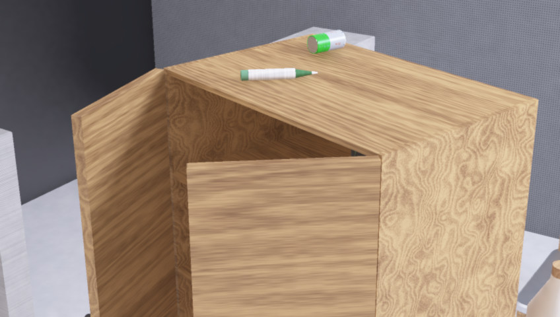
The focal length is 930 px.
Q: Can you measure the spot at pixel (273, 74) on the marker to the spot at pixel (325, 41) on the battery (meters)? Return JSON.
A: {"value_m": 0.142}
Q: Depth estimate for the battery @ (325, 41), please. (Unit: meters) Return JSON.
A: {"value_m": 1.304}
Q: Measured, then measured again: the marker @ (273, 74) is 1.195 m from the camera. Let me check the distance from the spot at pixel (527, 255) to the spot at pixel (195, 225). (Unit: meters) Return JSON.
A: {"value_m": 3.234}
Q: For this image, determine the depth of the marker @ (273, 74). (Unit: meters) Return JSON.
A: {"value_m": 1.195}
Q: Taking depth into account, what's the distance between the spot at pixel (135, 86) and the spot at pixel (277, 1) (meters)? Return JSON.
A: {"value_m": 3.399}
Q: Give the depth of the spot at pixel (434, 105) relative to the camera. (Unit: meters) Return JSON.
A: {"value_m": 1.109}
